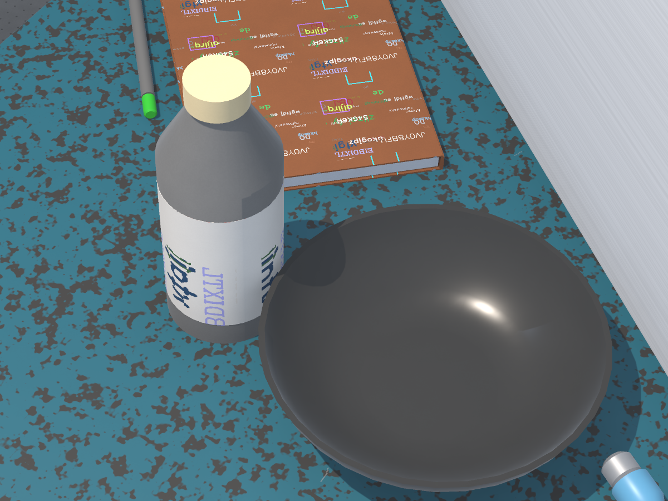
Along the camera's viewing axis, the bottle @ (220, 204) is 70.6 cm out.
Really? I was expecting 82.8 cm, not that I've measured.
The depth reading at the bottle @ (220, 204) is 70.6 cm.
